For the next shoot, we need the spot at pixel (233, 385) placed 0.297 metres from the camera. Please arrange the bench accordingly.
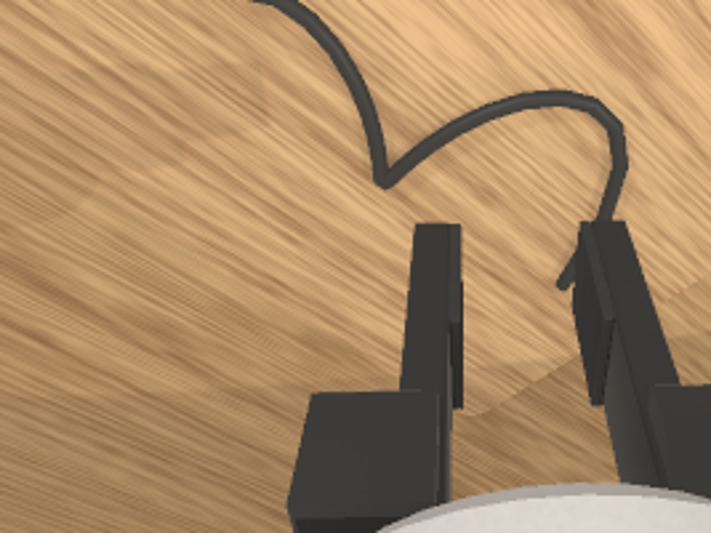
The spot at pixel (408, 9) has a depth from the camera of 0.218 metres.
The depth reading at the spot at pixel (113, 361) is 0.365 metres.
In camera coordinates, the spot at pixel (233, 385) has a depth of 0.368 metres.
